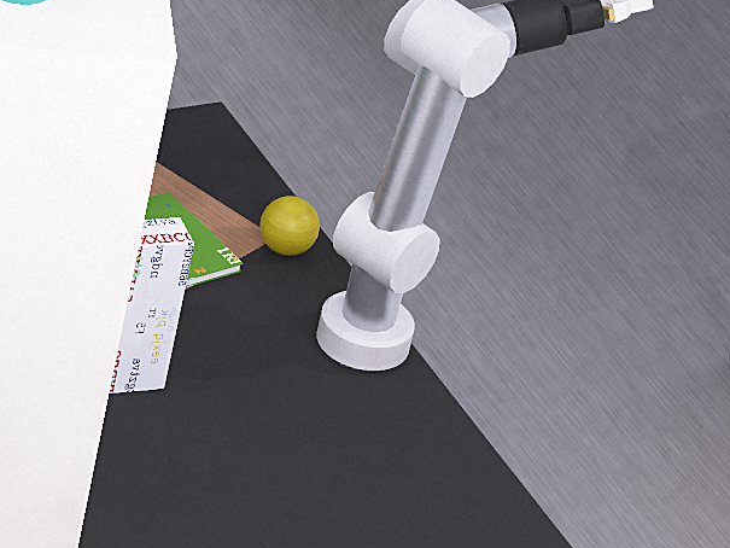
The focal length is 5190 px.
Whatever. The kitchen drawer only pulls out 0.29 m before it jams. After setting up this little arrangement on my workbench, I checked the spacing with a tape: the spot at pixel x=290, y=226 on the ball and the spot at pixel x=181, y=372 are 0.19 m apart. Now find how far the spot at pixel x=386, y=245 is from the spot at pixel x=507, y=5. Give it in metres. 0.23 m
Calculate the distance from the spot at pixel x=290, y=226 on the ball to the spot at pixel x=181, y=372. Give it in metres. I get 0.19 m.
